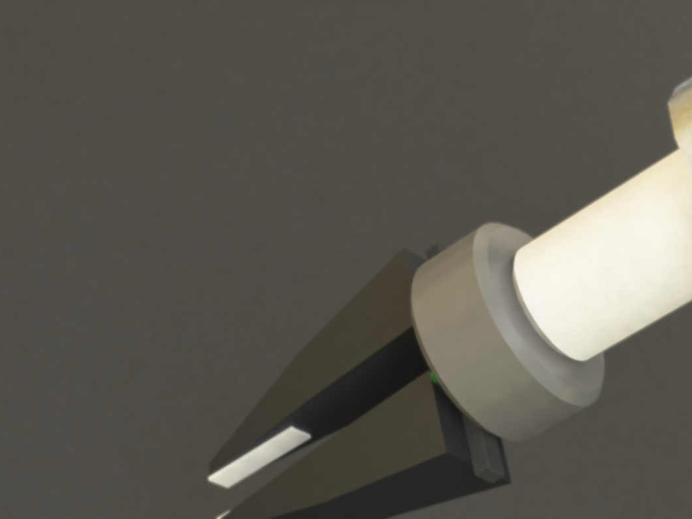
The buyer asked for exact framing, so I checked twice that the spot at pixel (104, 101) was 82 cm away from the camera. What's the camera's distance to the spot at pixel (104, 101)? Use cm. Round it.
82 cm
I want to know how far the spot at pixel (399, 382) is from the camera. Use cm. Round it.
55 cm
